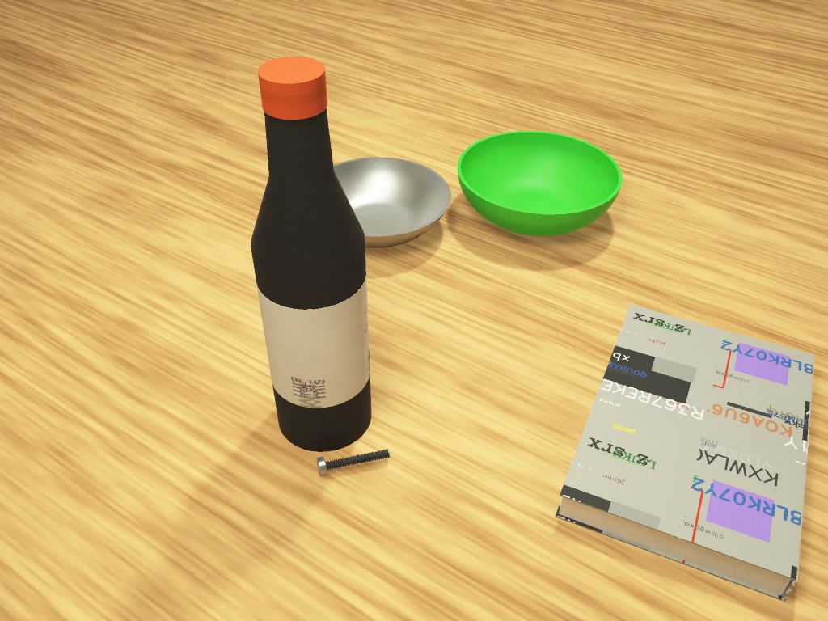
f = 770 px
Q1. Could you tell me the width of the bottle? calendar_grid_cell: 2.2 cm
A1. Approx. 5.7 cm.

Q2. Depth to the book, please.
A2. Approx. 44.8 cm.

